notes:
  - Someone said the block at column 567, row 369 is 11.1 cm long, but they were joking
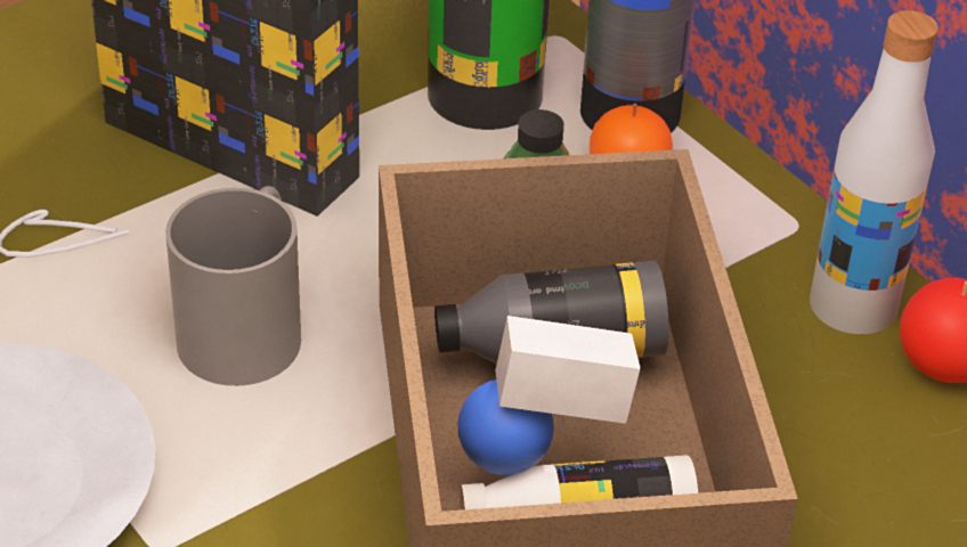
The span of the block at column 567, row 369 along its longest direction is 8.1 cm.
